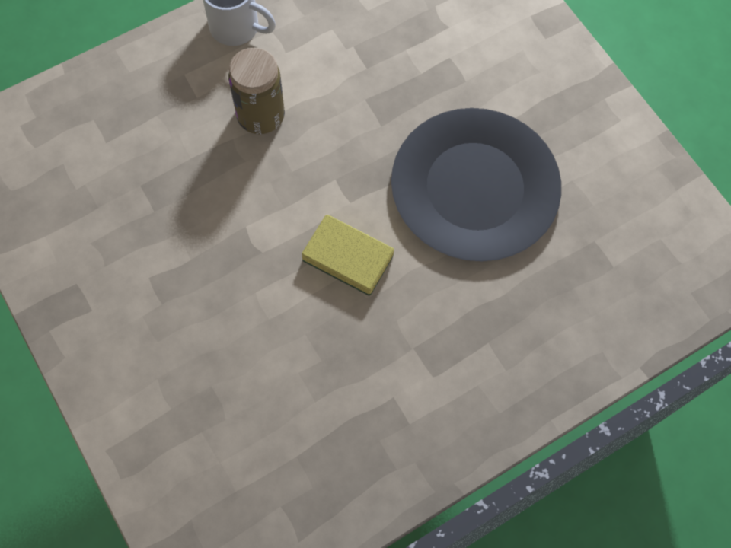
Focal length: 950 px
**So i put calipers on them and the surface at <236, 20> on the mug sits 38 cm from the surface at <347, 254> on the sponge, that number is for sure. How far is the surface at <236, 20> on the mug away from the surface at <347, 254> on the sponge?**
38 cm

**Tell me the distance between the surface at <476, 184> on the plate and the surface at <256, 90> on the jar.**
32.7 cm

